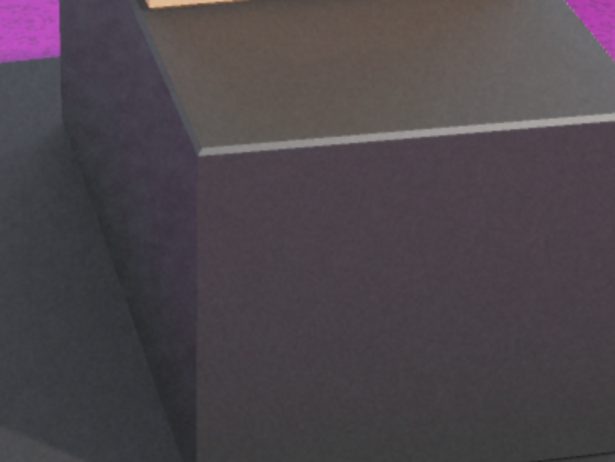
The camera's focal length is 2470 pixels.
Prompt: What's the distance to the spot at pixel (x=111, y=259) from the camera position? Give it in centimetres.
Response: about 44.6 centimeters

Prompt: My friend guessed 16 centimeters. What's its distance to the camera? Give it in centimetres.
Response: about 44.6 centimeters

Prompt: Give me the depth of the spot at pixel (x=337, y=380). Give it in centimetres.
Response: about 37.6 centimeters

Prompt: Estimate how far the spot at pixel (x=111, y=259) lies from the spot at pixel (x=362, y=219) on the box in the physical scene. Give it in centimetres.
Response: about 9.3 centimeters

